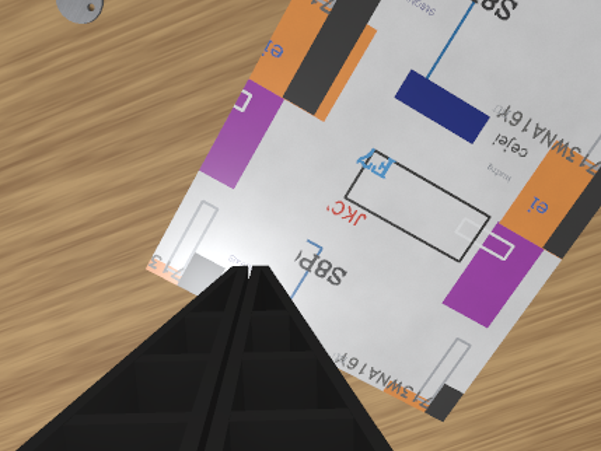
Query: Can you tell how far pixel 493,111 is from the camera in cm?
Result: 31.1
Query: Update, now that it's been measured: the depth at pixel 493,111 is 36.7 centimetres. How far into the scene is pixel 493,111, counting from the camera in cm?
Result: 36.7
